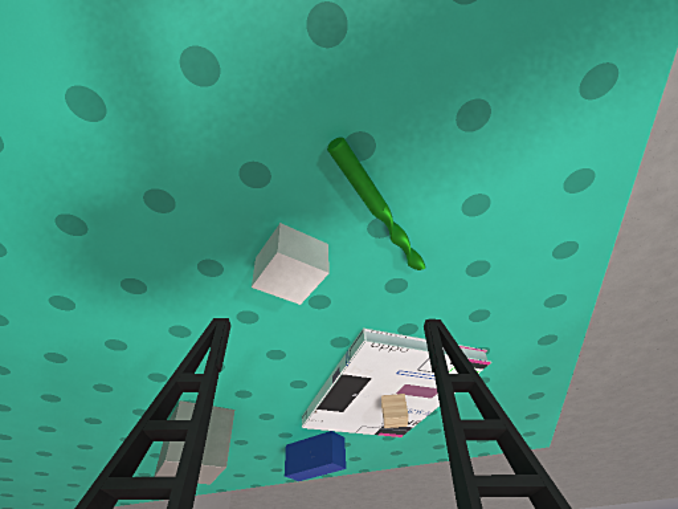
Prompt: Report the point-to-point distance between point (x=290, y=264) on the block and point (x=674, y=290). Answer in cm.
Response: 159.7

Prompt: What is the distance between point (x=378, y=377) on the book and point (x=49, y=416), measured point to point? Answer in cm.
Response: 34.1

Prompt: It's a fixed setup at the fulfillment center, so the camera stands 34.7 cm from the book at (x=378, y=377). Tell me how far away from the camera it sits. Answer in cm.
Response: 34.7

